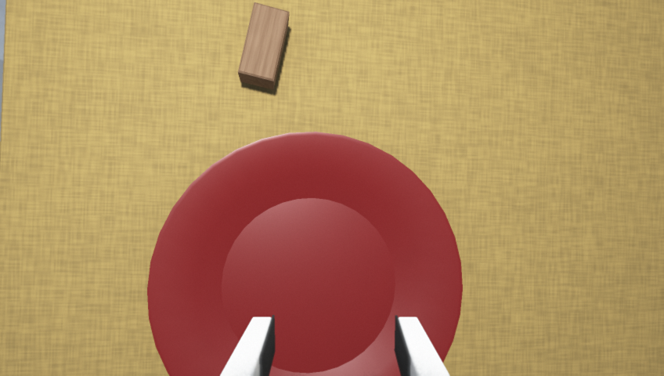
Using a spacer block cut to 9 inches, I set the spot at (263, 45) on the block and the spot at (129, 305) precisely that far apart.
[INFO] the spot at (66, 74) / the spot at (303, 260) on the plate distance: 9 inches
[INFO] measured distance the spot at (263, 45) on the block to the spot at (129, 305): 9 inches
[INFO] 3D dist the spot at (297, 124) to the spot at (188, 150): 4 inches
